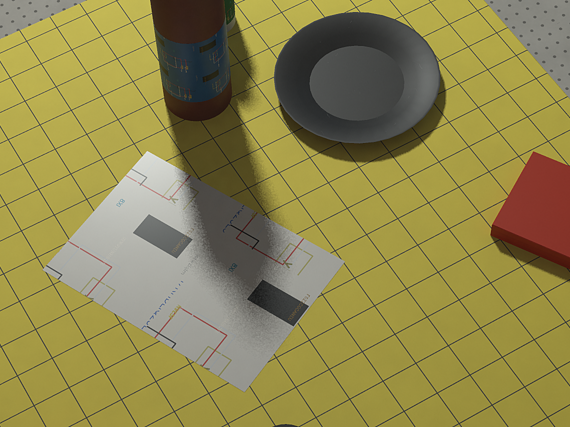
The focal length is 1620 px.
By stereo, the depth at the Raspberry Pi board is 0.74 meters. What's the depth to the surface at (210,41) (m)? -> 1.95 meters.
